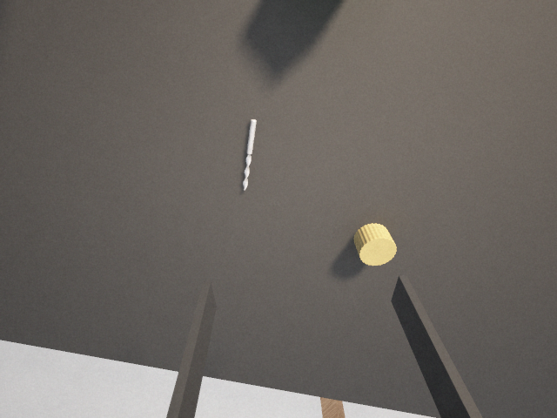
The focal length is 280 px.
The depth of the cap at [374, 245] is 23 cm.
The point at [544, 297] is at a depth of 30 cm.
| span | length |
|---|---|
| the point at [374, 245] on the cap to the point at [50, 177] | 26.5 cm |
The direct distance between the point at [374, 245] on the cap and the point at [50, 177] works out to 26.5 cm.
